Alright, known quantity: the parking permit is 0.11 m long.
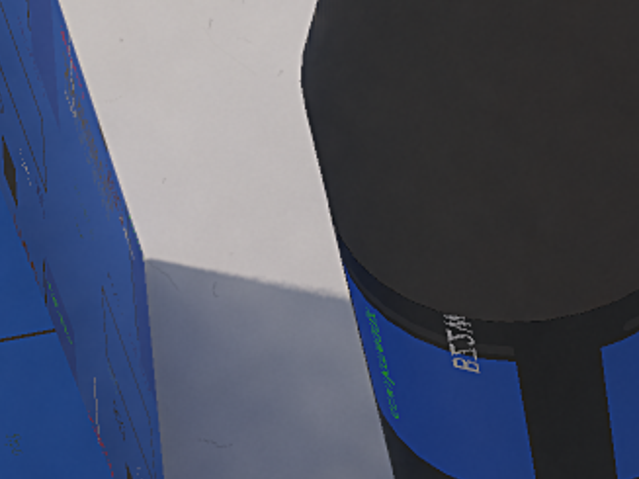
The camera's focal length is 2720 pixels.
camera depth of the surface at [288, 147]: 0.56 m
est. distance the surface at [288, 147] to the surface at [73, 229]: 0.11 m
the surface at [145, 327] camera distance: 0.53 m
